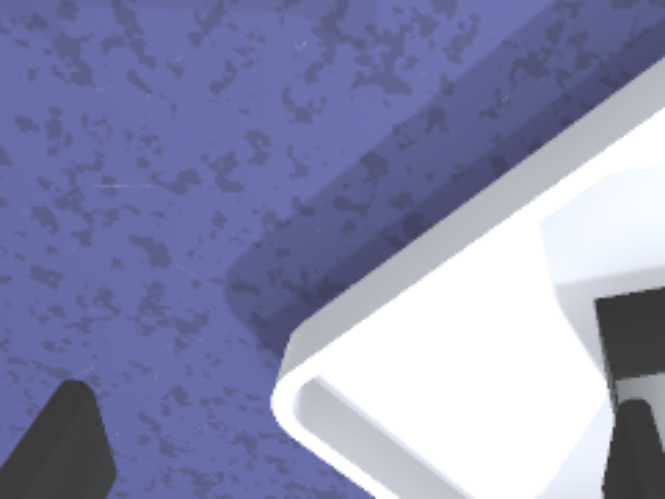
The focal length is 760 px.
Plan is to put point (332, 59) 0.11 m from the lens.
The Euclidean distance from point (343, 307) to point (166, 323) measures 0.08 m.
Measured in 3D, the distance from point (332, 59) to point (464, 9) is 0.05 m.
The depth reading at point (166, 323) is 0.33 m.
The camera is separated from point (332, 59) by 0.25 m.
